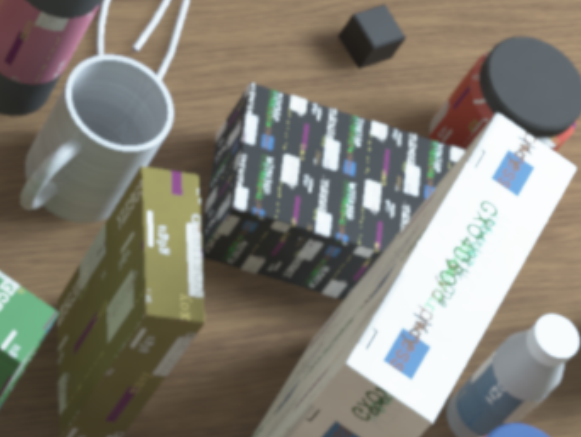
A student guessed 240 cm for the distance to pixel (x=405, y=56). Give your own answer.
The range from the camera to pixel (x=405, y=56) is 185 cm.
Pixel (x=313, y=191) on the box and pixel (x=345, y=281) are 7 cm apart.
